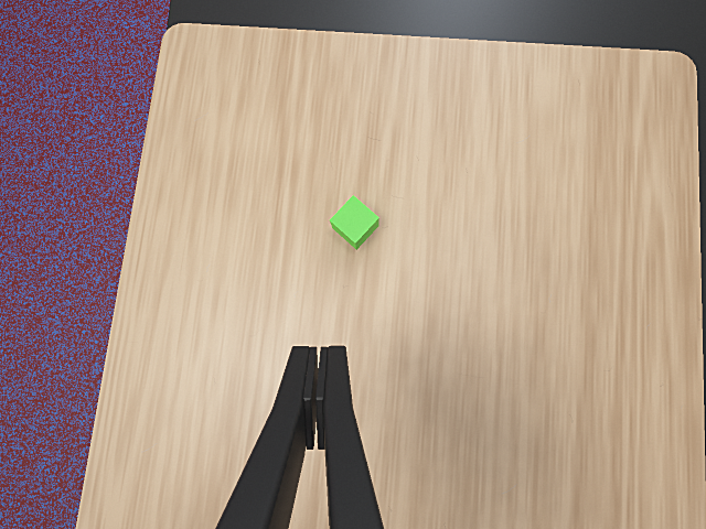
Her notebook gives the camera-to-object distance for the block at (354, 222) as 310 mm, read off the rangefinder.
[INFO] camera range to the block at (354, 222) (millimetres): 310
